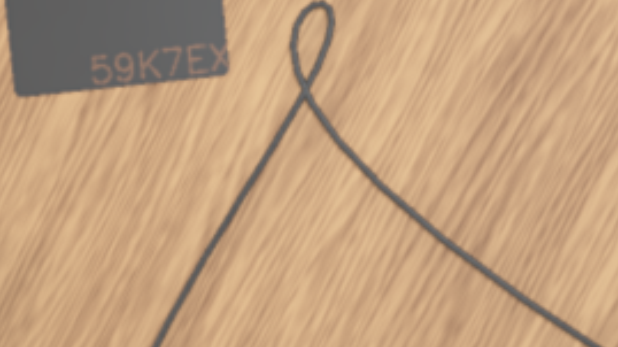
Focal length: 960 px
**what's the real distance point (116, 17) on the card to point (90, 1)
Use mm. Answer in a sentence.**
I'd say 12 millimeters.

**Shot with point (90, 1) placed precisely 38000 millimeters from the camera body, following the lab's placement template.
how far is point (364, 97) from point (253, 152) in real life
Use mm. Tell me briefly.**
~48 millimeters

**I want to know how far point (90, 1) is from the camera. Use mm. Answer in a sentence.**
Roughly 379 millimeters. The 38000 millimeters figure must have the wrong number or unit.

